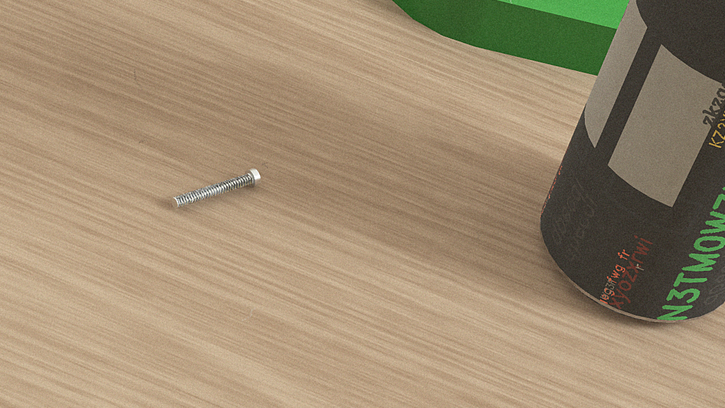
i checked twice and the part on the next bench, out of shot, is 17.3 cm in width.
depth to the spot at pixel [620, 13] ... 56.8 cm
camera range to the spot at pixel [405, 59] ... 53.1 cm
